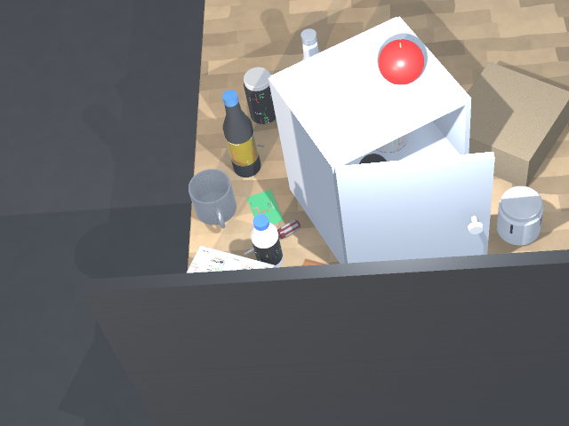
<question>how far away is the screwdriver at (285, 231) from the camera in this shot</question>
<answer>6.8 ft</answer>
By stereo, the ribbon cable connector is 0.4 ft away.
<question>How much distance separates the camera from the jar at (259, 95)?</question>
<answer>7.2 ft</answer>
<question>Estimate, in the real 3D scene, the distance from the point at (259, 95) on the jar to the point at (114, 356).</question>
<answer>2.9 ft</answer>
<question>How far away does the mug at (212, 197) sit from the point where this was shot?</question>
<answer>7.1 ft</answer>
